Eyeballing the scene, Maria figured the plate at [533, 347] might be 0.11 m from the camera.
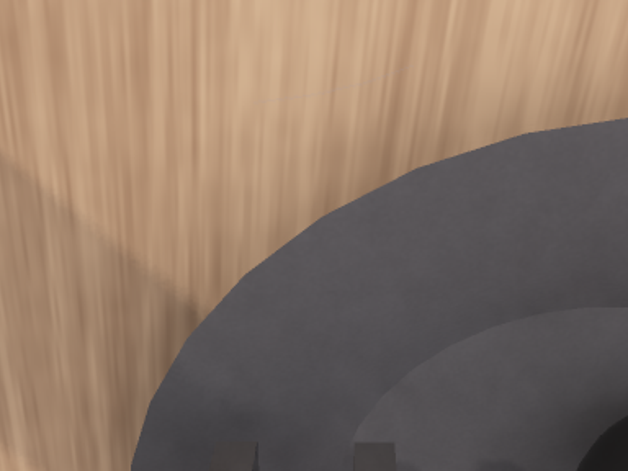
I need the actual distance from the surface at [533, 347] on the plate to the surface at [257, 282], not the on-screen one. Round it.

0.05 m.

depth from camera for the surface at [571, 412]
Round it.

0.1 m.

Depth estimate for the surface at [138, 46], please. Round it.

0.09 m.

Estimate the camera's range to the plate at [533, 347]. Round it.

0.1 m.

